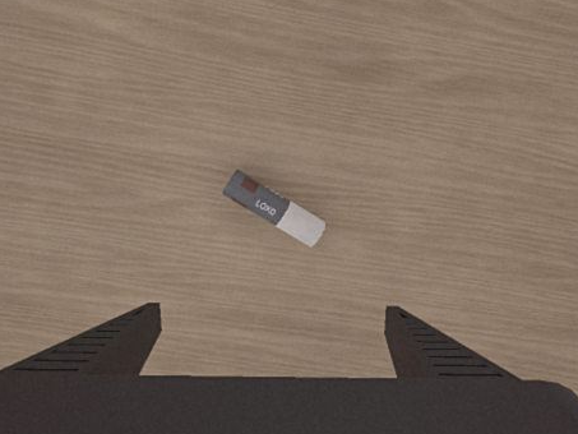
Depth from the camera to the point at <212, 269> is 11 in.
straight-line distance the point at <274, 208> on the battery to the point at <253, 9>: 4.5 in
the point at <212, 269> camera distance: 11 in
